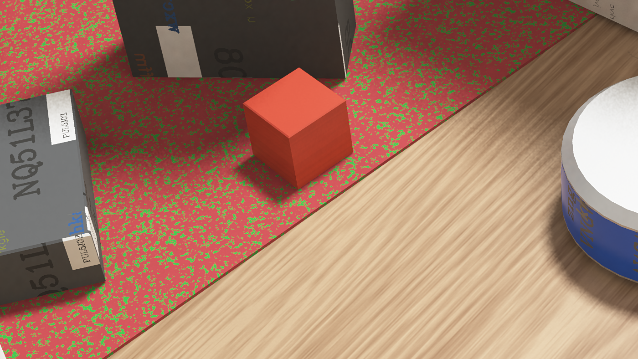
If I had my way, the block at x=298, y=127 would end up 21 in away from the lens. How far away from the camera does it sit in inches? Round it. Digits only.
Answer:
23
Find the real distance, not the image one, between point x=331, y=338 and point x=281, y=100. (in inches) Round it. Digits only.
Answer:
4
